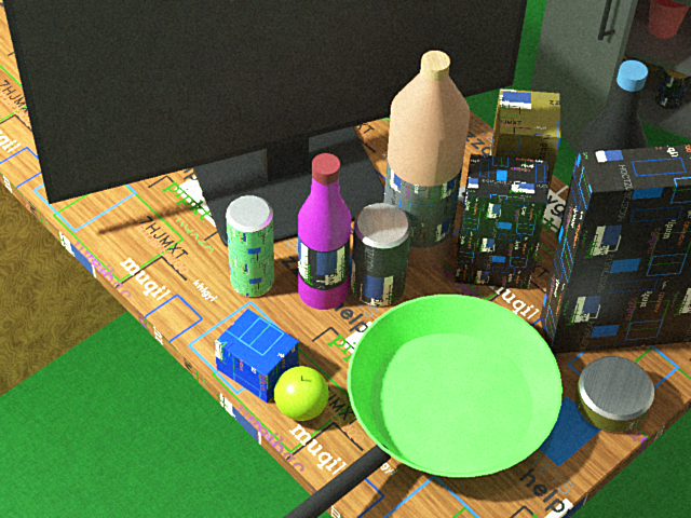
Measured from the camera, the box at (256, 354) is 156 cm away.
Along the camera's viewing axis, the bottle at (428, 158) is 155 cm out.
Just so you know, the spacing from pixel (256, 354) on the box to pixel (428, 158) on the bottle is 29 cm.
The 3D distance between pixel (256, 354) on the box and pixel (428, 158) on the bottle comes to 29 cm.
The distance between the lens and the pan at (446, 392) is 159 cm.
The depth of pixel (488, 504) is 151 cm.
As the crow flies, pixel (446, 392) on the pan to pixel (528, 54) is 182 cm.
